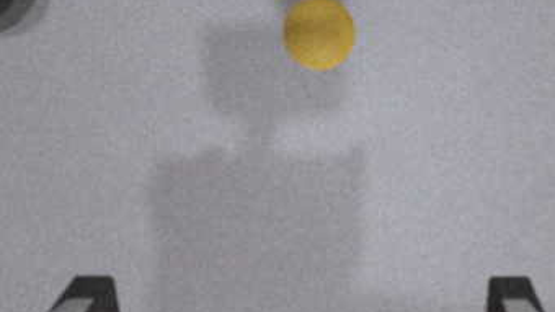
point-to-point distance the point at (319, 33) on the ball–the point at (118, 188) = 18.2 centimetres.
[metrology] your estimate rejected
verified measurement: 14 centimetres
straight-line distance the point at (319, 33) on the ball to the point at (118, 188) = 14 centimetres.
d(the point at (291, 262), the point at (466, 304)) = 12.2 centimetres.
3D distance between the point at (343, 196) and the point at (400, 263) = 6.7 centimetres.
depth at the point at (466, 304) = 39.3 centimetres.
